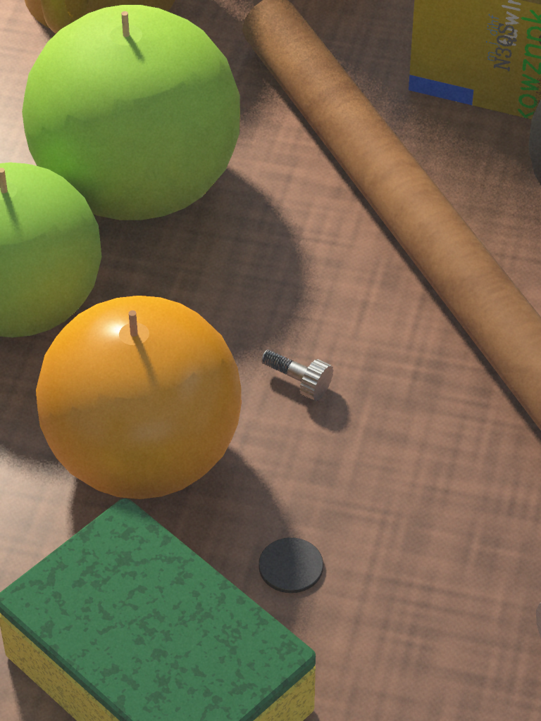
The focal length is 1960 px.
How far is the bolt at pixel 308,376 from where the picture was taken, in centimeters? 70.7 centimeters
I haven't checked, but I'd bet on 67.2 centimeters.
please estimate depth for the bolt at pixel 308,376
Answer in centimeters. 70.7 centimeters
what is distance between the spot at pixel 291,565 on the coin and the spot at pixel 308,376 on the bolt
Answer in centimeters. 7.6 centimeters
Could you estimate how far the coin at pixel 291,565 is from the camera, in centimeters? 66.5 centimeters
